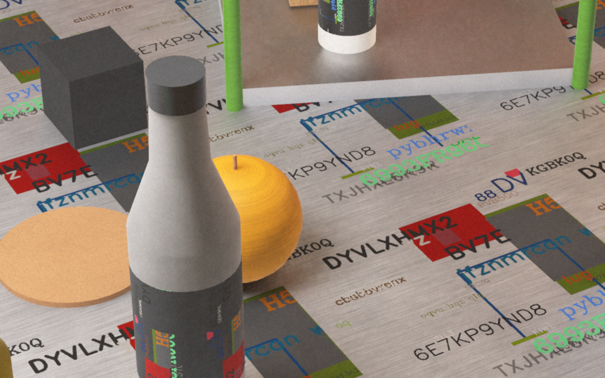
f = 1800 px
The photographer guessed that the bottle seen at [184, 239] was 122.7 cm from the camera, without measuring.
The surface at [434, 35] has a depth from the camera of 134.8 cm.
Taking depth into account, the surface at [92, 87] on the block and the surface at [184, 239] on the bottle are 33.6 cm apart.
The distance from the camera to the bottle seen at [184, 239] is 92.1 cm.
